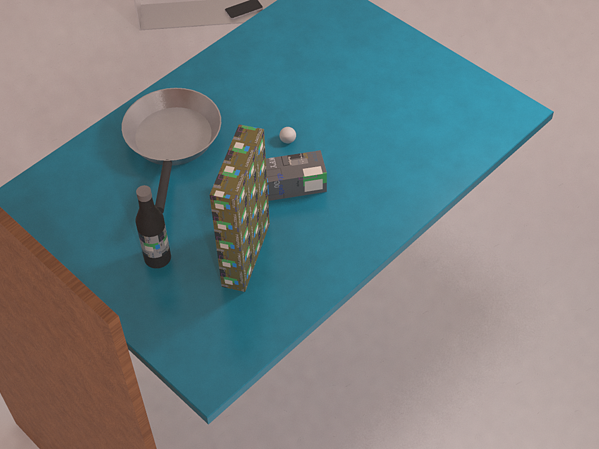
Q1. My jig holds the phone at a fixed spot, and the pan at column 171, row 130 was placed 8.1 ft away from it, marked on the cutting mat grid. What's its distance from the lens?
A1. 8.1 ft.

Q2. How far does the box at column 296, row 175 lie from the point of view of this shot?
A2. 7.5 ft.

